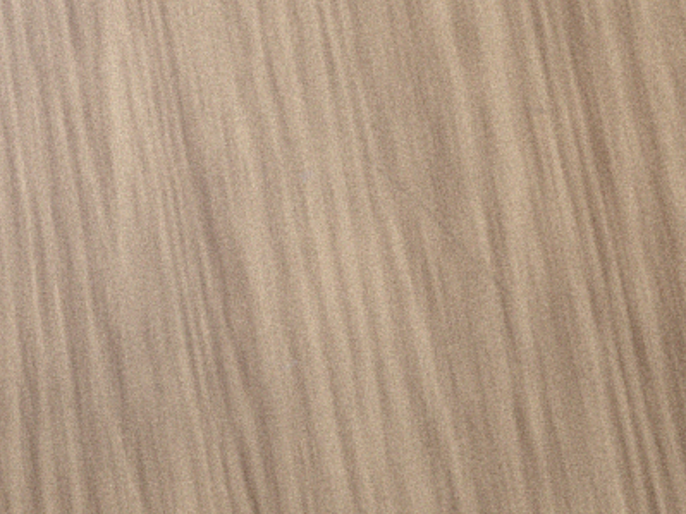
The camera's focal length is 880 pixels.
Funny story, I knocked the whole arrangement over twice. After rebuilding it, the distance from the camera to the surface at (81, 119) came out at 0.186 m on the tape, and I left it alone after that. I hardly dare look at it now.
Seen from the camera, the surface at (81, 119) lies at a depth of 0.186 m.
